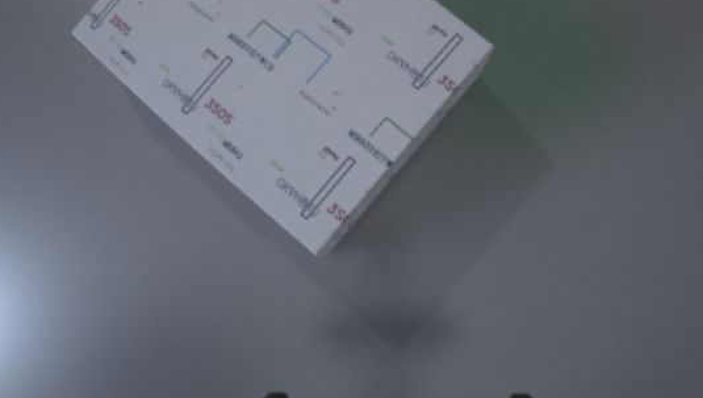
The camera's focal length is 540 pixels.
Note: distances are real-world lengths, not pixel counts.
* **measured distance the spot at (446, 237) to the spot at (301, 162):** 3 in
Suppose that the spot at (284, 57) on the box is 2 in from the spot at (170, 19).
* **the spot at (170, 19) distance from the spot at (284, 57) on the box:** 2 in
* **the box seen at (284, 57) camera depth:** 7 in
